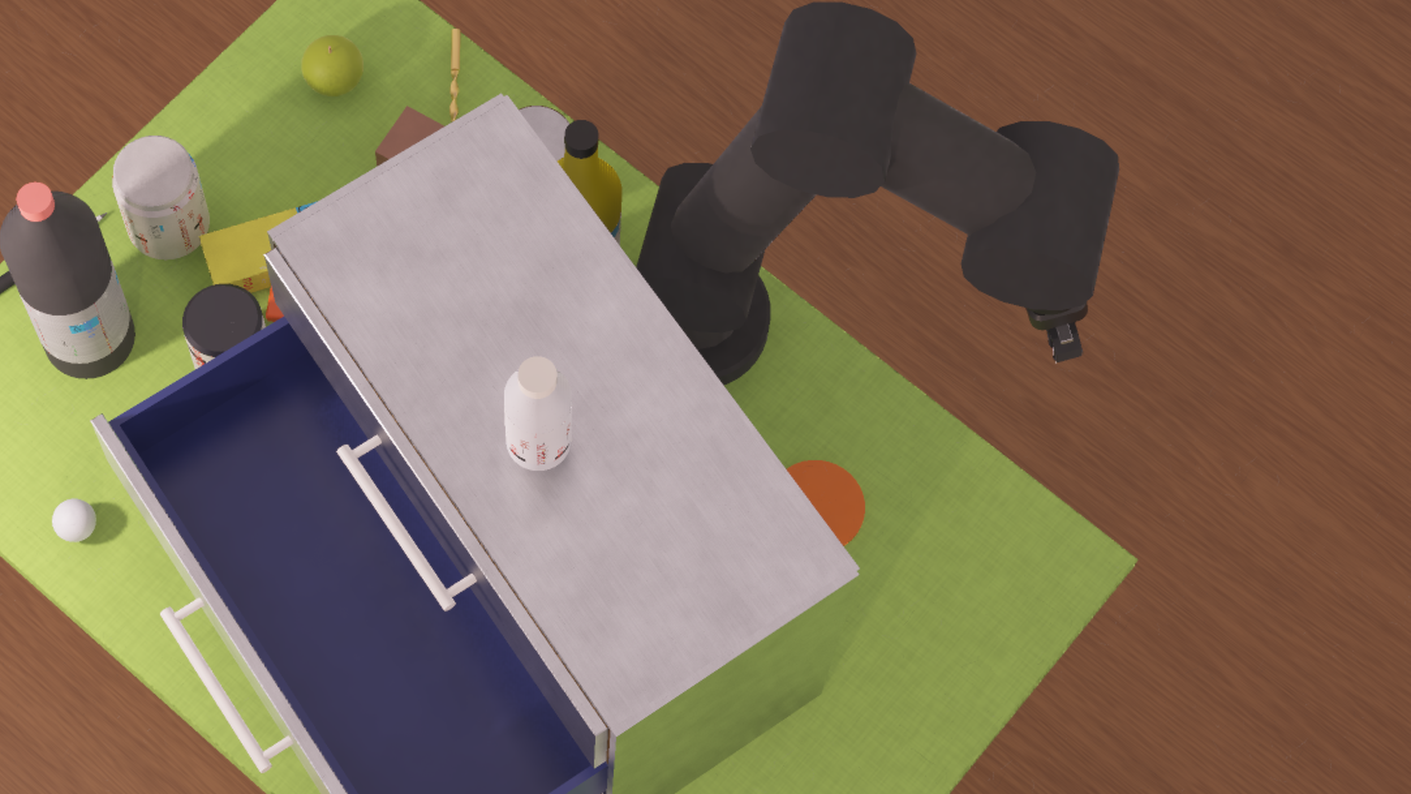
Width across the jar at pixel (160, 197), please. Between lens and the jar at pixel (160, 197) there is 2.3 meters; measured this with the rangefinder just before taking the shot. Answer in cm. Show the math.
Depth ~ 230.0 cm (your figure)
Opposite edges: (120, 211), (201, 184)
Apparent size = sqrt((201 - 120)**2 + (211 - 184)**2) = 85 px
Focal length ~ 2800 px
Physical size = depth * apparent size / focal length = 230.0 * 85 / 2800 = 7.0 cm
